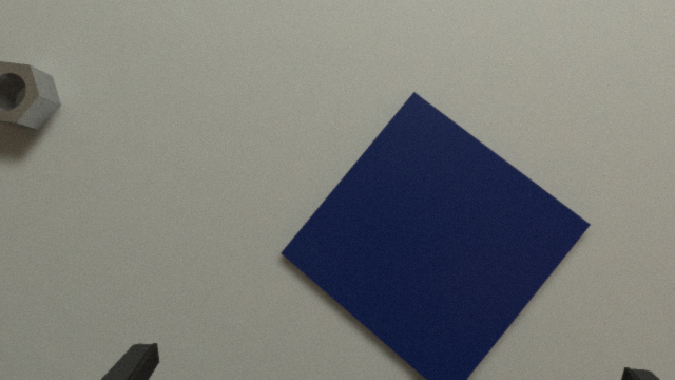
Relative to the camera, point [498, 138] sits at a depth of 0.137 m.
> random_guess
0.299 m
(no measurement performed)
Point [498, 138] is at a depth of 0.137 m.
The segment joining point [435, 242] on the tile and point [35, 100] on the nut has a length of 0.133 m.
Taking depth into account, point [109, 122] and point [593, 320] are 0.163 m apart.
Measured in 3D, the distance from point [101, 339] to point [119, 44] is 0.098 m.
